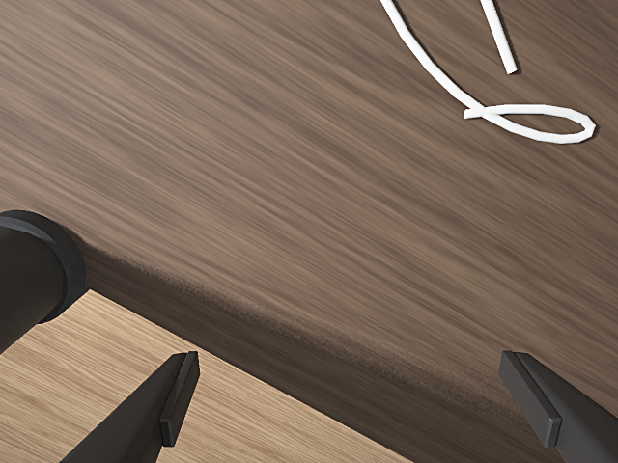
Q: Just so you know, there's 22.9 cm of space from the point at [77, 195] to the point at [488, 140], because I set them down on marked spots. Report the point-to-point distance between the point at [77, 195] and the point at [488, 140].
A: 22.9 cm
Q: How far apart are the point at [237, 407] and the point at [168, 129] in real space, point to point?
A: 86.7 cm
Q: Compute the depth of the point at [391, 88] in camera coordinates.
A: 22 cm
